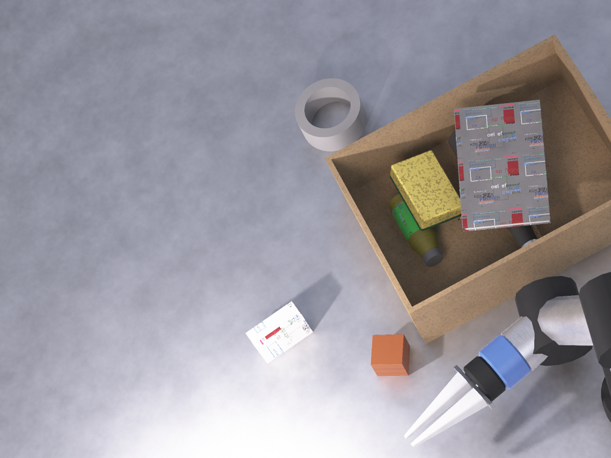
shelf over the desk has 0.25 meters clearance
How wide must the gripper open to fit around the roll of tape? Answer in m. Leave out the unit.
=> 0.11
